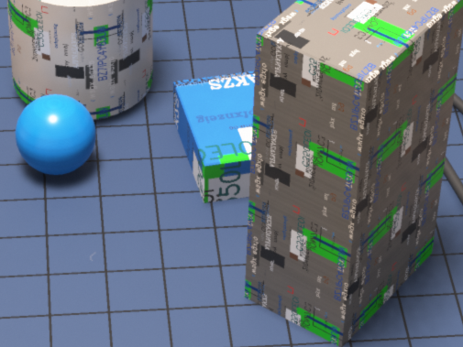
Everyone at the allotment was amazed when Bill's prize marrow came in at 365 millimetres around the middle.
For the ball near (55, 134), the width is 42 millimetres.
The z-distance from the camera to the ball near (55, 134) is 936 millimetres.
